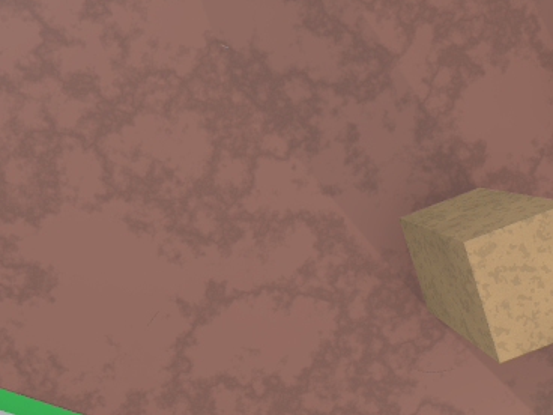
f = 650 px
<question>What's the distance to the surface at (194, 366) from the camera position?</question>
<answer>37.9 cm</answer>
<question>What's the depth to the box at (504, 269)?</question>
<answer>29.2 cm</answer>
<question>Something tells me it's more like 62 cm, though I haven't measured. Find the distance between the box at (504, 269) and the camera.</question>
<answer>29.2 cm</answer>
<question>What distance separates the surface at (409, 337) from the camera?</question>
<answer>39.2 cm</answer>
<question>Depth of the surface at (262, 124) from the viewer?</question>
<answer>37 cm</answer>
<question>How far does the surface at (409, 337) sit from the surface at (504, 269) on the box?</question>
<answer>11.5 cm</answer>
